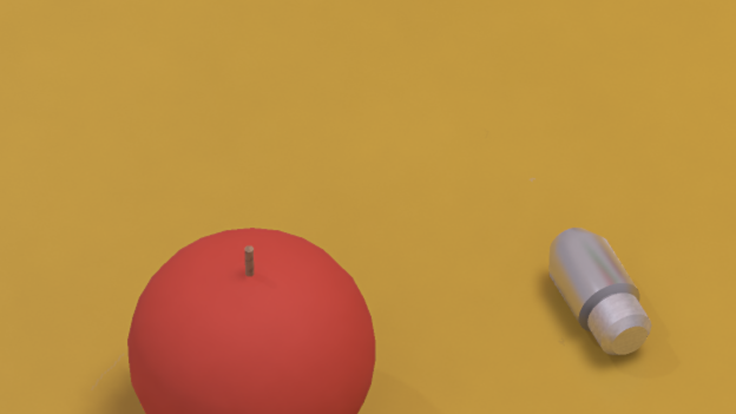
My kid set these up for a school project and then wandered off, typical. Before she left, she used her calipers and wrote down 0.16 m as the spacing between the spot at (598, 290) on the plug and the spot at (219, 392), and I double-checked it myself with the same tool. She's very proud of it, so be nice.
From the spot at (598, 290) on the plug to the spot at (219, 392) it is 0.16 m.
